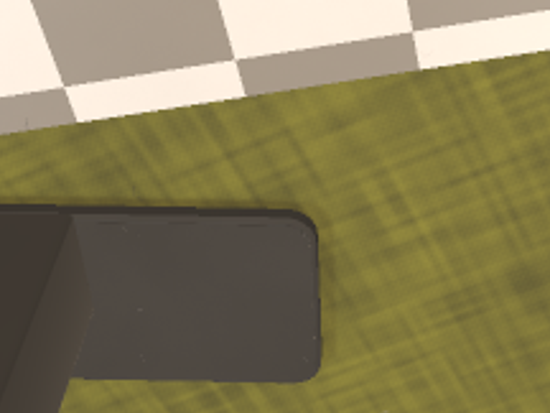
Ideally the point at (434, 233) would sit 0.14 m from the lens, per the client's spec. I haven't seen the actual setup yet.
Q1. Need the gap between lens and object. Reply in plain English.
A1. It's 0.346 m away.

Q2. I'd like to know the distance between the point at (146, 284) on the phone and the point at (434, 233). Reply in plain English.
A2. They're about 0.097 m apart.

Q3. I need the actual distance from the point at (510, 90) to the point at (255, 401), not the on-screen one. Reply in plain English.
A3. approx 0.156 m

